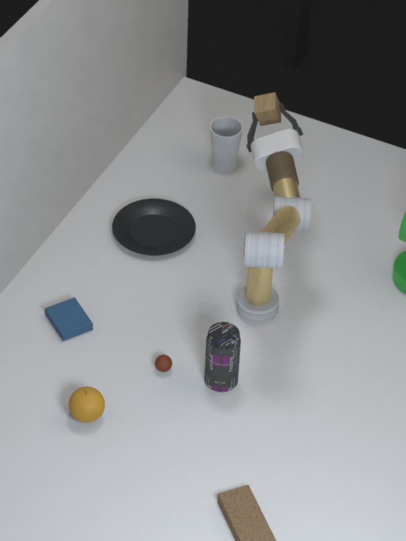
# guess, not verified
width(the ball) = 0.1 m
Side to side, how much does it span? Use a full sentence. The width of the ball is 0.03 m.
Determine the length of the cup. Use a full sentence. The span of the cup along its longest direction is 0.13 m.
